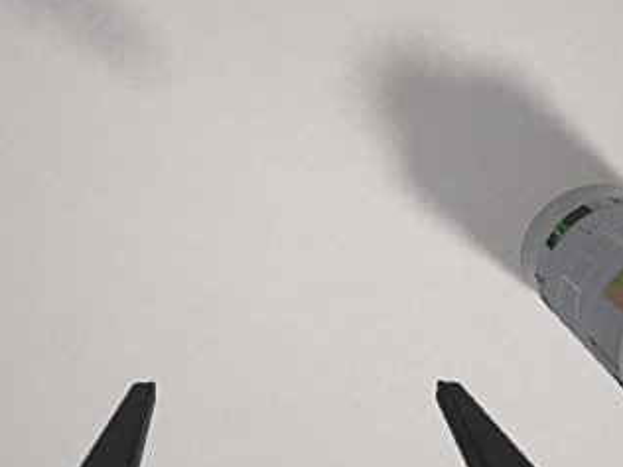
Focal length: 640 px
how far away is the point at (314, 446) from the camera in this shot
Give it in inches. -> Somewhere near 11.9 inches.
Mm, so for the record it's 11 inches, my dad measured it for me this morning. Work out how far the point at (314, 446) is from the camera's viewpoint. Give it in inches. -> That's given as 11 inches.
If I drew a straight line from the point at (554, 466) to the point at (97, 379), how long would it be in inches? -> 7.9 inches
